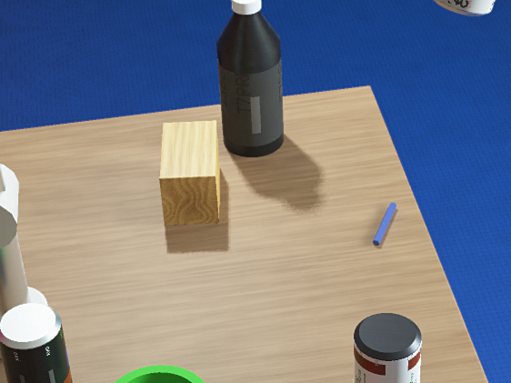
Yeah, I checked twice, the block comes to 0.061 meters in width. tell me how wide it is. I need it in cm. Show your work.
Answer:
Actual size ≈ 6.1 cm, as given
Answer: 6.1 cm
